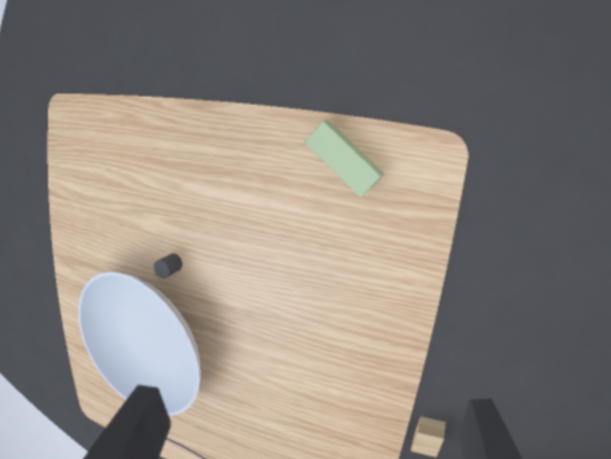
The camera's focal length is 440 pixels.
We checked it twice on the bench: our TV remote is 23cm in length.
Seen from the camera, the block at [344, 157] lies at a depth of 30cm.
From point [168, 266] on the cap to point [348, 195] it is 17cm.
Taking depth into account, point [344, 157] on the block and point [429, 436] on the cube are 24cm apart.
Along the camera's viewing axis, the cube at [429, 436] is 33cm out.
